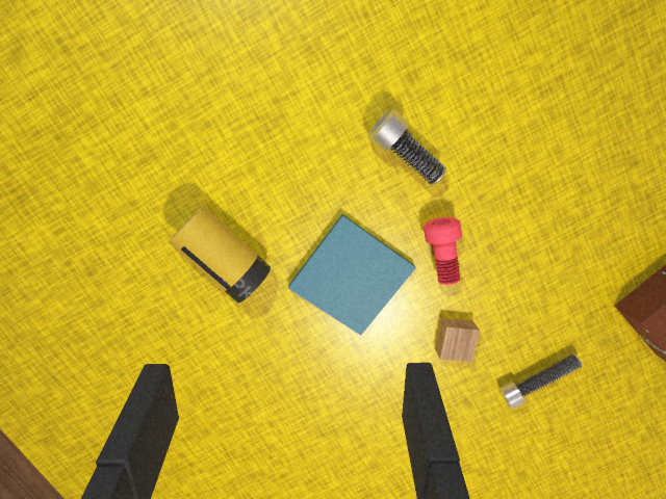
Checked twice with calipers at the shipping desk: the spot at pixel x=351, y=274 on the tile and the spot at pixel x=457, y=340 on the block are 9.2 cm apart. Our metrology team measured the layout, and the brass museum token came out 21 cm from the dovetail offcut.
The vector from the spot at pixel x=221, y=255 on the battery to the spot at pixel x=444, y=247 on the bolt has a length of 14.8 cm.
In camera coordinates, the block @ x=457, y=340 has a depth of 36 cm.
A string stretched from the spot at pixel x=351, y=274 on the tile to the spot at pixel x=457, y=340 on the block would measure 9.2 cm.
